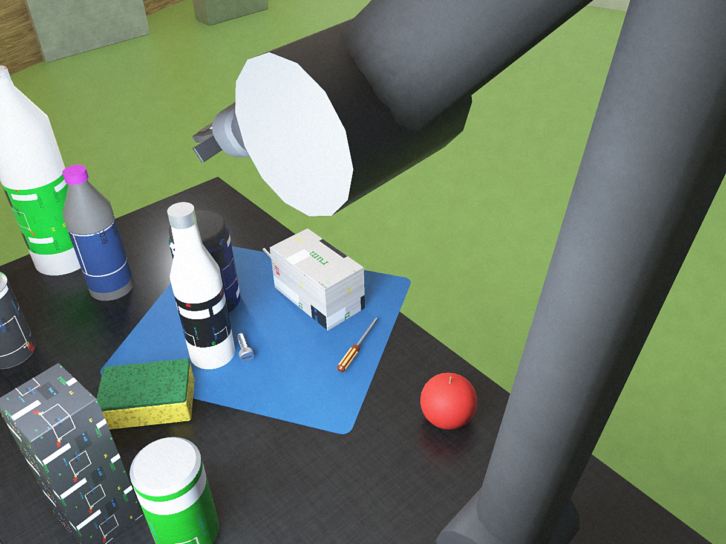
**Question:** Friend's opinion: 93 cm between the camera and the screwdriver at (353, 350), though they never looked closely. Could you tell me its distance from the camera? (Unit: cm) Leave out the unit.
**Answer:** 92.2

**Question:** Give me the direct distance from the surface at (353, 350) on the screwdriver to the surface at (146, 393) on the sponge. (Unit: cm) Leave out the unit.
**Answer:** 26.3

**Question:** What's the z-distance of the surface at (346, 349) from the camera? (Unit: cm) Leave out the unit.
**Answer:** 94

